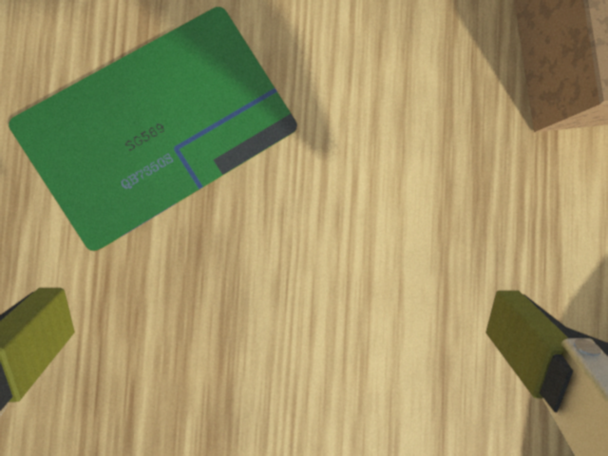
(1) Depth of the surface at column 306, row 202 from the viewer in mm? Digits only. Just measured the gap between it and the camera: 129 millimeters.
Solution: 129
